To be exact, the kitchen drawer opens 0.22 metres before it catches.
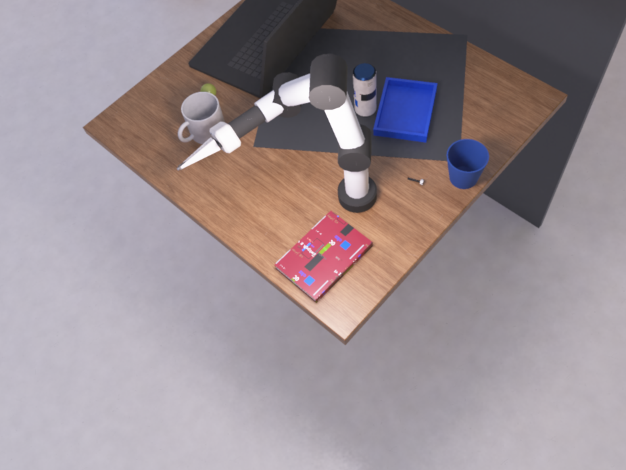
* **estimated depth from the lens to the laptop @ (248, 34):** 1.78 metres.
